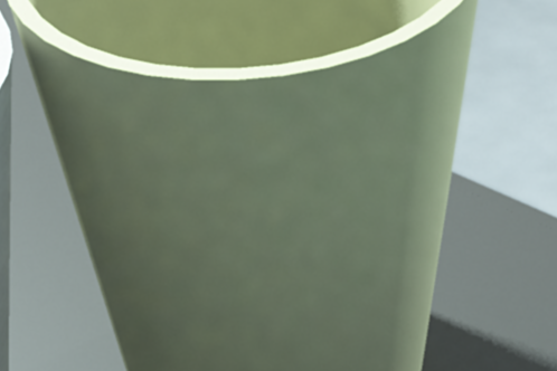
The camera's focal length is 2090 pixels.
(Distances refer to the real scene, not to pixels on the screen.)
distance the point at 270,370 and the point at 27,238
9.2 cm
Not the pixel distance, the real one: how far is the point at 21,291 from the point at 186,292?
7.8 cm
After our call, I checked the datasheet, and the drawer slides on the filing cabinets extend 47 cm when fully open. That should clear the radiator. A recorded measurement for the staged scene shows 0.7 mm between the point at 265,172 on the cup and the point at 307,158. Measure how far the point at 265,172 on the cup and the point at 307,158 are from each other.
Roughly 0.7 cm. The 0.7 mm figure must have the wrong number or unit.
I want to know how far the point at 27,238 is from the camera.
42.7 cm
